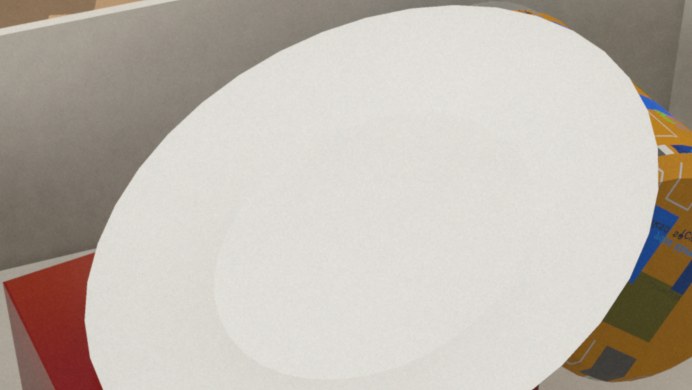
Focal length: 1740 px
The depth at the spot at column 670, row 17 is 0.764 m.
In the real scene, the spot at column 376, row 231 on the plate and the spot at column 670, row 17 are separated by 0.24 m, point to point.
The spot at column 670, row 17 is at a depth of 0.764 m.
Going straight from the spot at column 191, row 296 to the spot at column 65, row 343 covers 0.051 m.
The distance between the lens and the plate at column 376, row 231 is 0.585 m.
